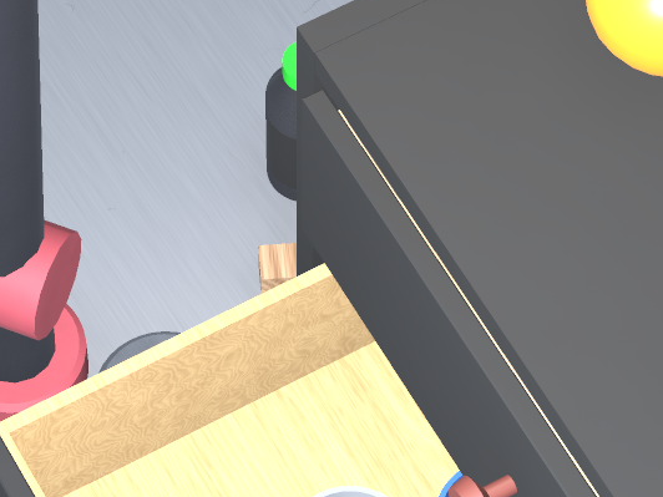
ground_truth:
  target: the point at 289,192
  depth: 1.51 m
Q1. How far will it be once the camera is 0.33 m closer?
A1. 1.18 m

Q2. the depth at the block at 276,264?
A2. Approximately 1.48 m

